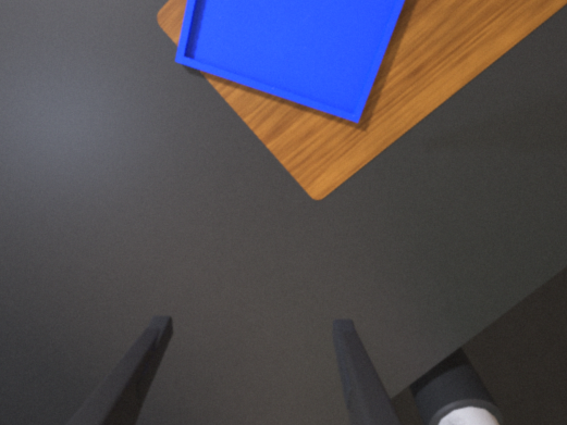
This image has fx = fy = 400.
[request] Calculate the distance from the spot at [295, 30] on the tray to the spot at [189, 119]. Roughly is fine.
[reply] The distance is about 12 centimetres.
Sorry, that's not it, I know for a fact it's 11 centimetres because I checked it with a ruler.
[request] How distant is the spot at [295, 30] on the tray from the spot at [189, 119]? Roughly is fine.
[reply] The answer is 11 centimetres.
